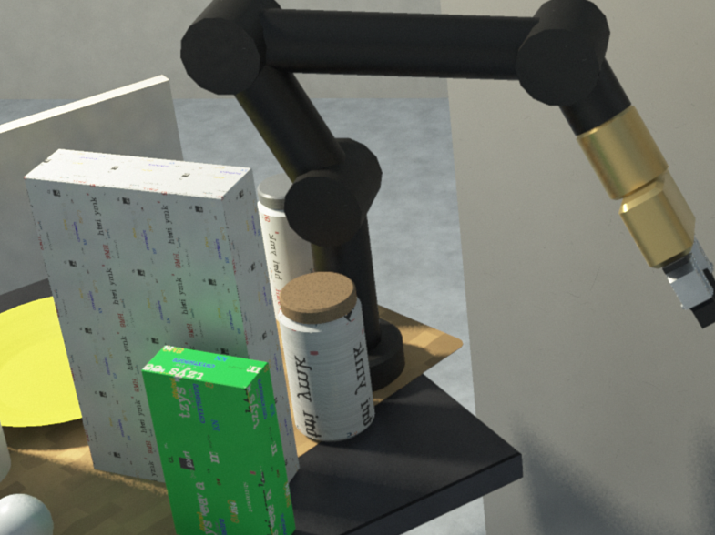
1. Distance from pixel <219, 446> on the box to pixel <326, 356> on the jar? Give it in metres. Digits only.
0.16
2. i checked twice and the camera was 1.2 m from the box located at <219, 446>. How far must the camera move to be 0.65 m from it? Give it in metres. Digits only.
0.55
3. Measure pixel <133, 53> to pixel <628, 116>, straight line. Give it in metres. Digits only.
2.85
